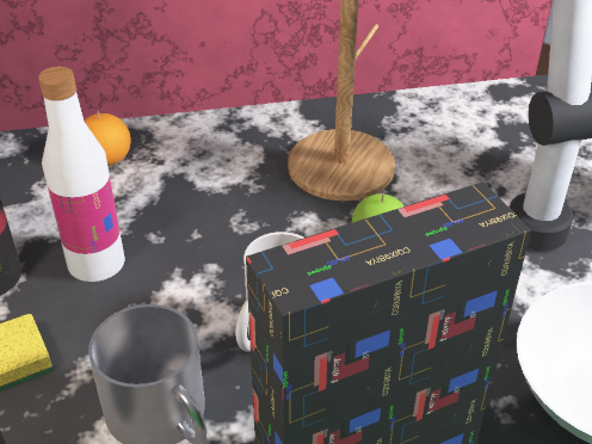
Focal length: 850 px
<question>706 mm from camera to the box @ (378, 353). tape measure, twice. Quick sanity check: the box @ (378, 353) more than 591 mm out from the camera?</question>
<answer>Yes.</answer>
